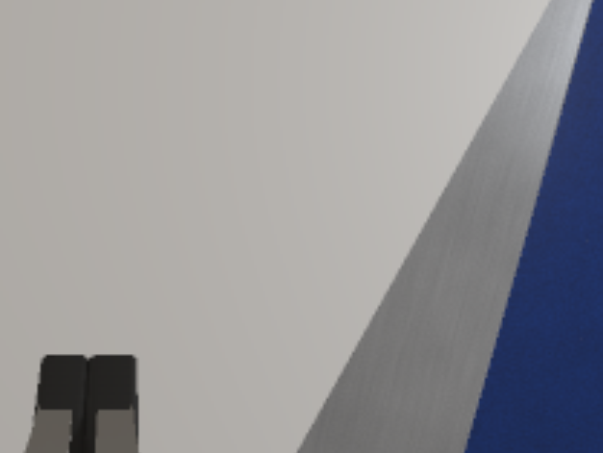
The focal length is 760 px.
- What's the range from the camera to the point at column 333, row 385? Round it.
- around 10in
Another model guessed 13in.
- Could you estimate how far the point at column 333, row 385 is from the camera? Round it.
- around 10in
